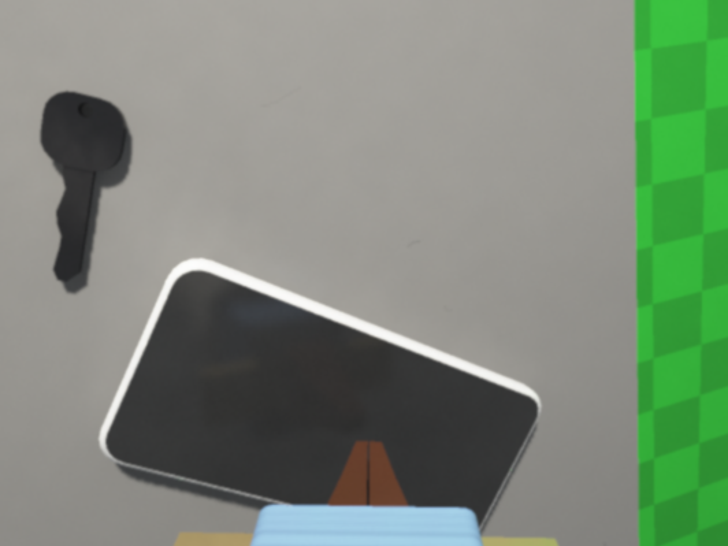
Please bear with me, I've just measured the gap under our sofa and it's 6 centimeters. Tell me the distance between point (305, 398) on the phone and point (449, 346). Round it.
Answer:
approximately 6 centimeters
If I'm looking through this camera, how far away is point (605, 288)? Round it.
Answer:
approximately 20 centimeters
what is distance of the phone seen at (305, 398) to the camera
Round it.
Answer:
approximately 17 centimeters
